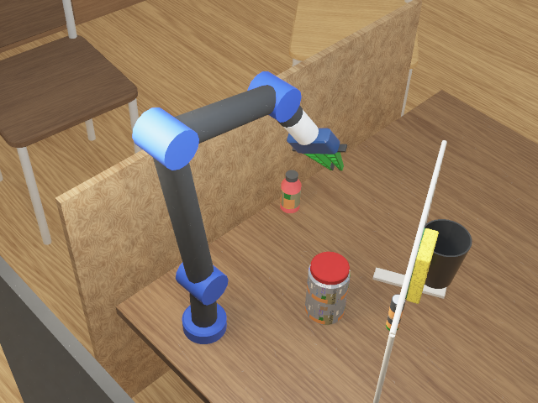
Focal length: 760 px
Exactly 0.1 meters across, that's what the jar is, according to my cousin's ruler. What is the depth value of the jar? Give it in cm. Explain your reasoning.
Actual span ≈ 10.0 cm (as stated)
Opposite edges: (307, 285), (347, 291)
Apparent span = sqrt((347 - 307)^2 + (291 - 285)^2) = 40 px
Depth = focal length * actual span / apparent span = 760 * 10.0 / 40 = 190.0 cm
